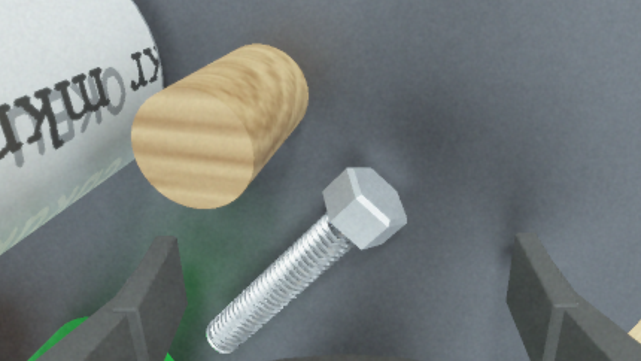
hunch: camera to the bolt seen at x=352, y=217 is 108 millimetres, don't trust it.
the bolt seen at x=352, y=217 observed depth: 134 millimetres
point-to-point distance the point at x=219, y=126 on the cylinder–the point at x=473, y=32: 65 millimetres
